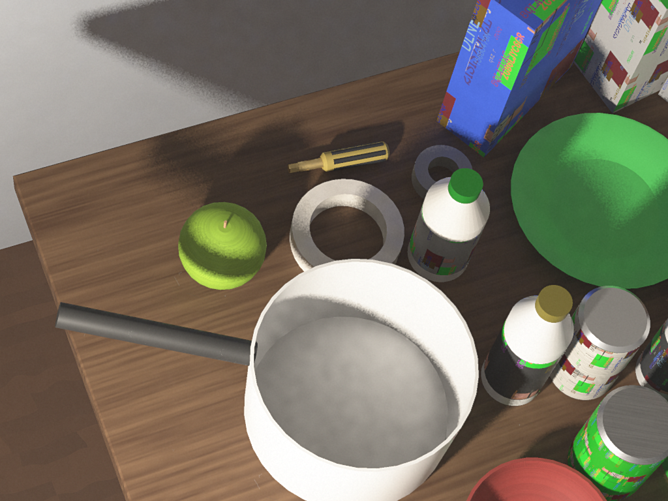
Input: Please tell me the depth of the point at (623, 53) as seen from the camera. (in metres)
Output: 1.57 meters
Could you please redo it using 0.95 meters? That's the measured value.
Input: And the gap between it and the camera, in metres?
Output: 0.95 meters
